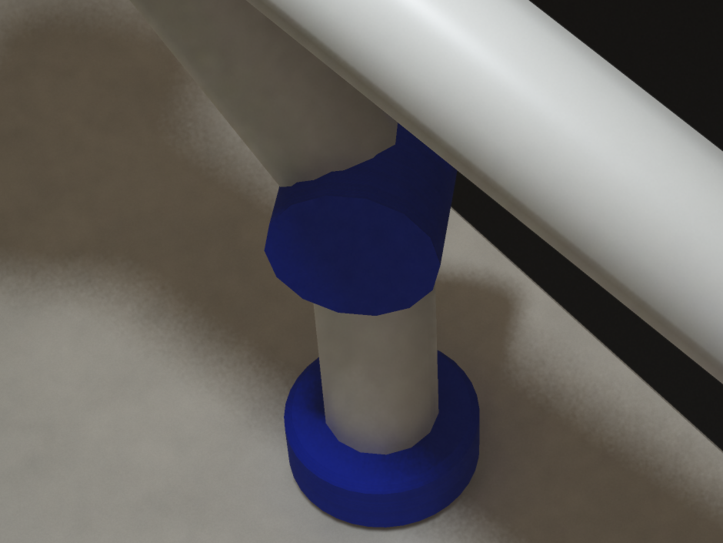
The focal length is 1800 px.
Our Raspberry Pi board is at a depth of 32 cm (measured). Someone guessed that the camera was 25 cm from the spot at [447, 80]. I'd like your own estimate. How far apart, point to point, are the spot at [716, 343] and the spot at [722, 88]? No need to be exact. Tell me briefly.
The distance is about 143 cm.

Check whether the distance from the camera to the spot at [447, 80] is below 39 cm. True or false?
false

